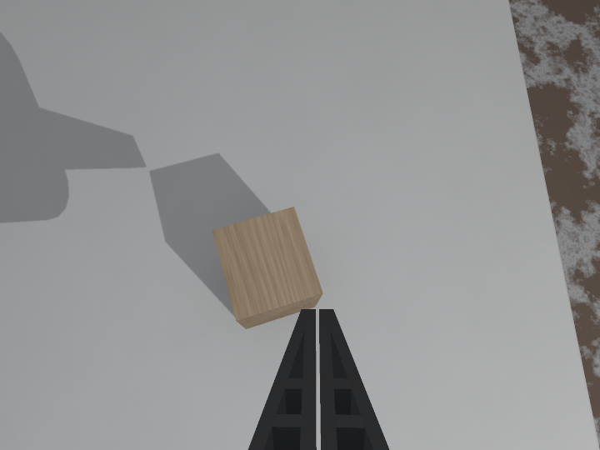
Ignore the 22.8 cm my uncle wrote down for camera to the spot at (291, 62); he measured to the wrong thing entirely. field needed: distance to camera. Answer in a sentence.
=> Seen from the camera, the spot at (291, 62) lies at a depth of 25.9 cm.
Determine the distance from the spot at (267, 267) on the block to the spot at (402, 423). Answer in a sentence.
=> The Euclidean distance from the spot at (267, 267) on the block to the spot at (402, 423) measures 10.2 cm.
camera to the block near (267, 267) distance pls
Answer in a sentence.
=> The block near (267, 267) sits 17.1 cm from the camera.
